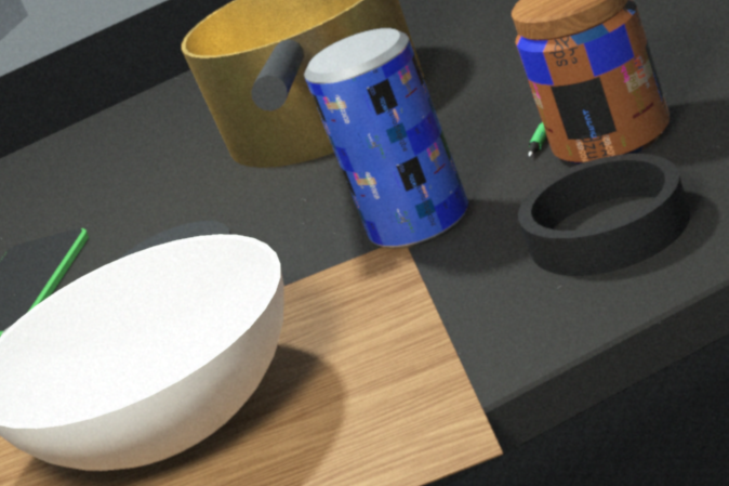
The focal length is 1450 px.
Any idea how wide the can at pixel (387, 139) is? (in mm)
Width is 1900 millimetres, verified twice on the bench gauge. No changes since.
1900 millimetres can't be right. It looks like about 64 millimetres.
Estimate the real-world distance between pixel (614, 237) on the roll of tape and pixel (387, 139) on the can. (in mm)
roughly 153 millimetres
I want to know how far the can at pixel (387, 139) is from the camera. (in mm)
roughly 855 millimetres
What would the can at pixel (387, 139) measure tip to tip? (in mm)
roughly 132 millimetres
